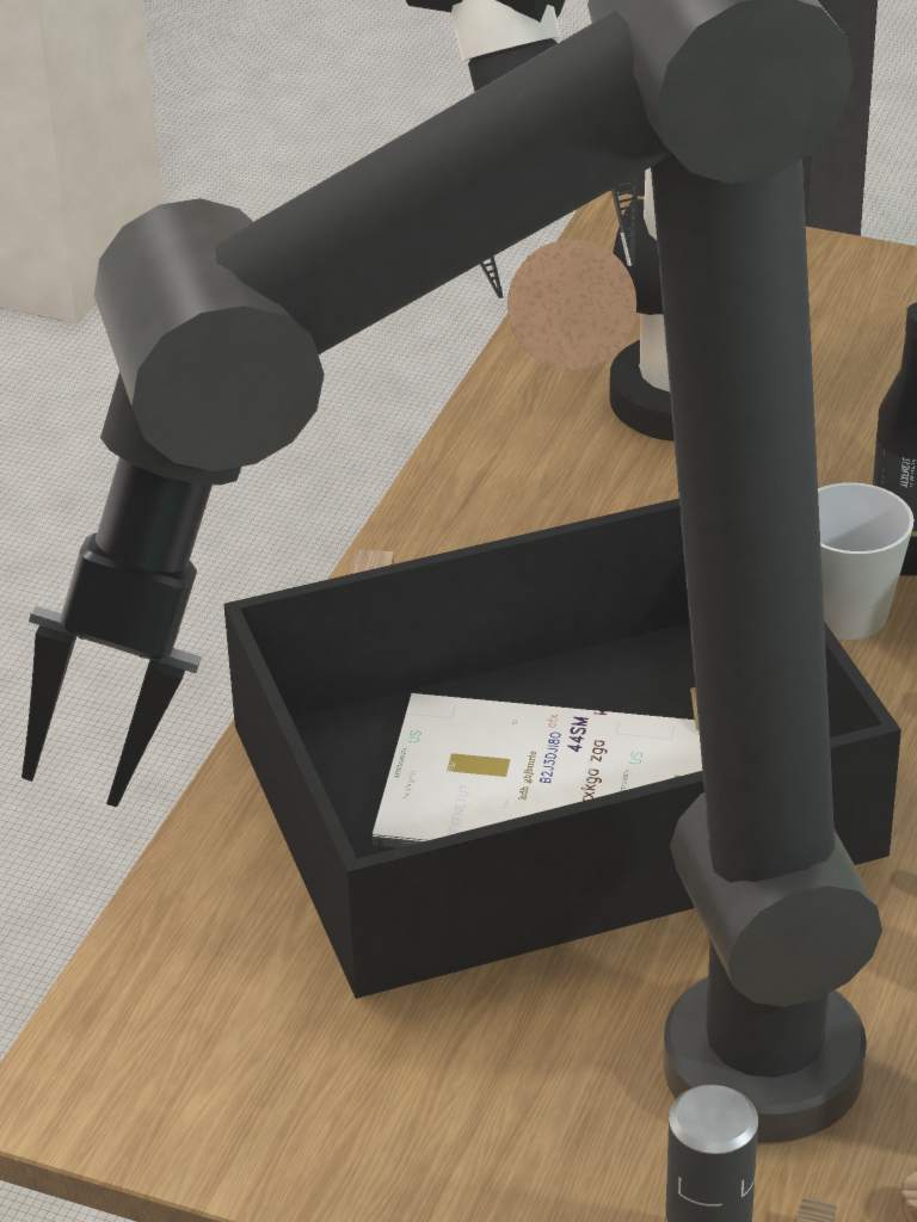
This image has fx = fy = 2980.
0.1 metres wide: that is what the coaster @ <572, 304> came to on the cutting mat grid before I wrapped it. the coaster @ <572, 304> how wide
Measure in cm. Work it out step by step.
True size = 10.0 cm, as given
There's nothing to calculate: the width is 10.0 cm.
